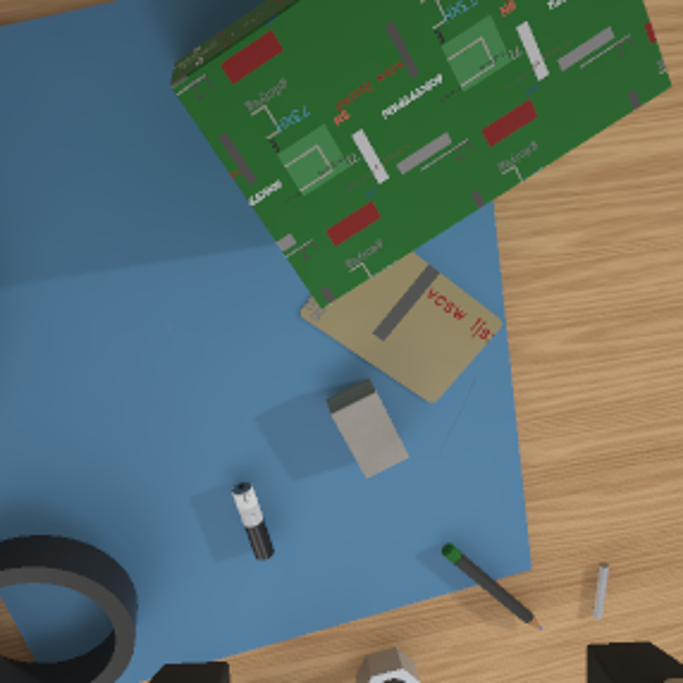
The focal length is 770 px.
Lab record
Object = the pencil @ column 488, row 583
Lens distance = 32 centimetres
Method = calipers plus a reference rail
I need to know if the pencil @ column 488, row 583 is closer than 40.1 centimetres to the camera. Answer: Yes.
